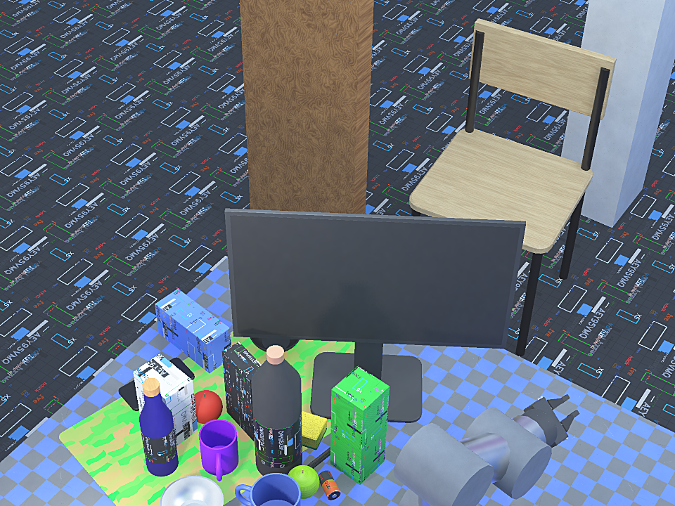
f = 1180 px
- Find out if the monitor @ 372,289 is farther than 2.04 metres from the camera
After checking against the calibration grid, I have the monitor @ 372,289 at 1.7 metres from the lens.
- no
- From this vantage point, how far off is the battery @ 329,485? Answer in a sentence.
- Measured from the camera, the battery @ 329,485 is 1.7 metres away.
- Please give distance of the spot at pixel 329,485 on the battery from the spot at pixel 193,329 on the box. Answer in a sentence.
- A string stretched from the spot at pixel 329,485 on the battery to the spot at pixel 193,329 on the box would measure 0.34 metres.
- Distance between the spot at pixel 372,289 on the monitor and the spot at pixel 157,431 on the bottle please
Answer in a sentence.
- The spot at pixel 372,289 on the monitor and the spot at pixel 157,431 on the bottle are 0.36 metres apart.
